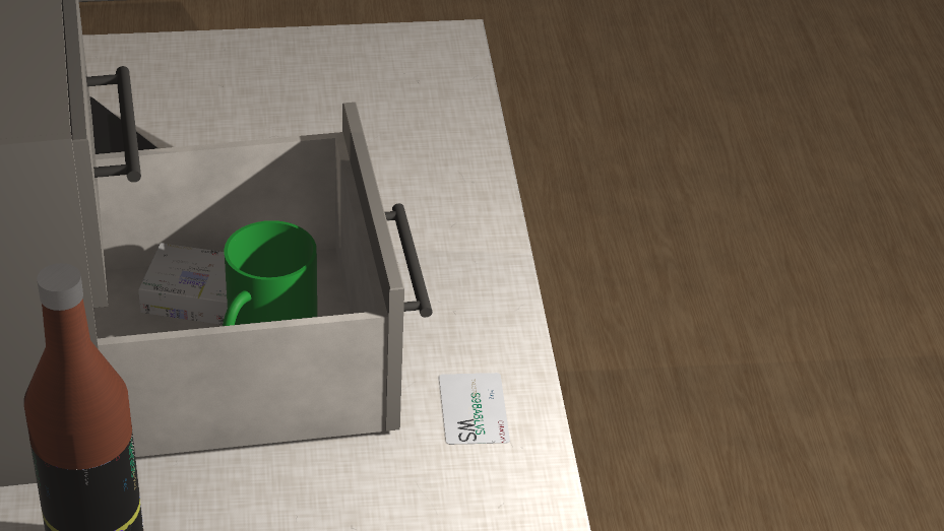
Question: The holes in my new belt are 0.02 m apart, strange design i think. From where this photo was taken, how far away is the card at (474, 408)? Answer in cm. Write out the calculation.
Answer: Actual size ≈ 5.3 cm
Edge pixels: (444, 411), (504, 405)
Size in the image = √((504 − 444)² + (411 − 405)²) = 60 px
Focal length ≈ 1850 px
Distance from the camera = focal length × actual size ÷ size in the image = 1850 × 5.3 ÷ 60 = 163.4 cm
